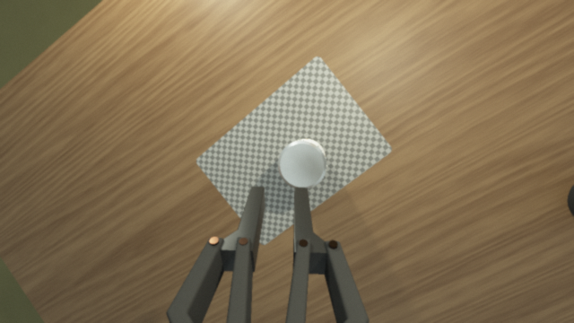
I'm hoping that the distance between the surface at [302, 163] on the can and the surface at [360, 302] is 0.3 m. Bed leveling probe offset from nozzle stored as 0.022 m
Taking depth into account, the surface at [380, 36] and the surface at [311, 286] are 0.489 m apart.
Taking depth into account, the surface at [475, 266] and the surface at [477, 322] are 0.112 m apart.
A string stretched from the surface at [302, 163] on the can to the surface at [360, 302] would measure 0.292 m.
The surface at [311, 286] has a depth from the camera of 0.531 m.
